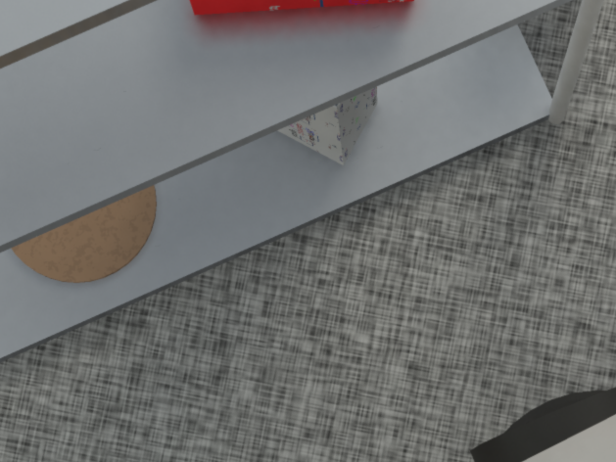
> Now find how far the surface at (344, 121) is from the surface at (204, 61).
7.6 in
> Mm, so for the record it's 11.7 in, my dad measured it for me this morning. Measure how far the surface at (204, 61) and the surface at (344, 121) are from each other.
11.7 in
